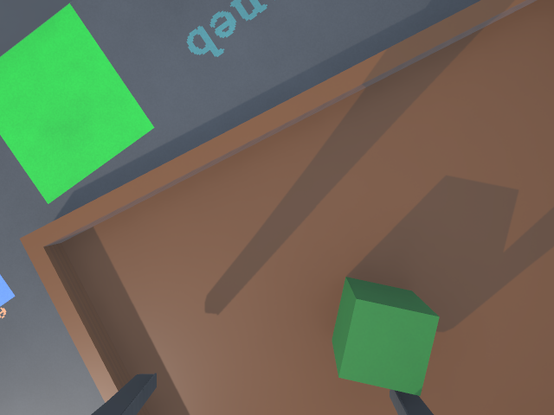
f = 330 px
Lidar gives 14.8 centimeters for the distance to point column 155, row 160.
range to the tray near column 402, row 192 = 13.7 centimeters
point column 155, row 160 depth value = 14.8 centimeters
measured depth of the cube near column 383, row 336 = 11.2 centimeters
